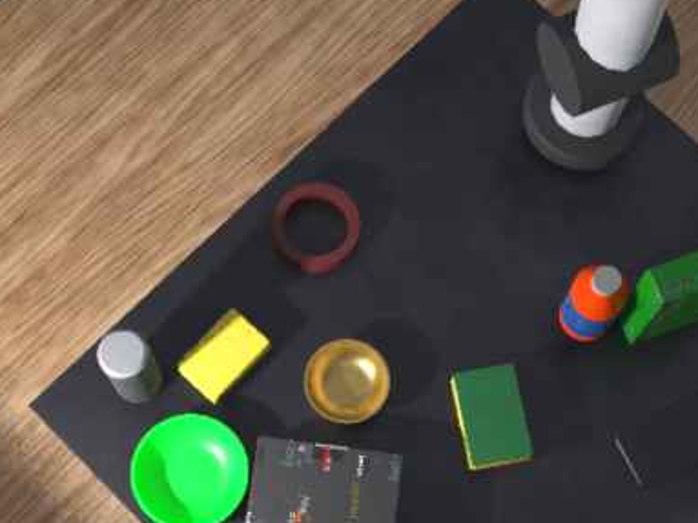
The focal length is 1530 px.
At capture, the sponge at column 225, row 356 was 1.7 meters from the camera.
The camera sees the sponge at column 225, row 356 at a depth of 1.7 meters.
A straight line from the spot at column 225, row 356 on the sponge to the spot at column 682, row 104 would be 1.38 meters long.
